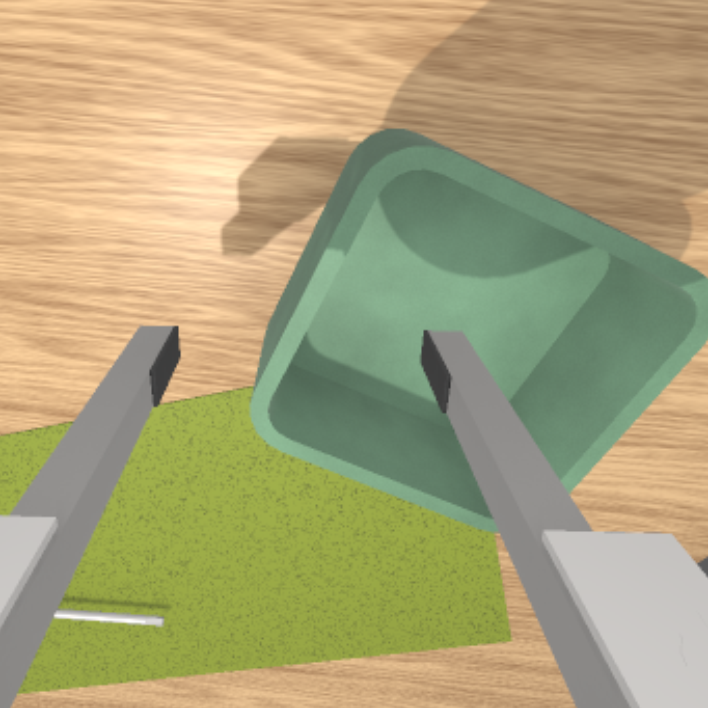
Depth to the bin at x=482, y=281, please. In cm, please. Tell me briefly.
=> Looks like 21 centimetres.
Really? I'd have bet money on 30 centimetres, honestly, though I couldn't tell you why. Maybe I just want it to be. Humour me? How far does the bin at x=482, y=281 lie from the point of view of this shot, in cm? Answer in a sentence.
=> I'd estimate 21 centimetres.
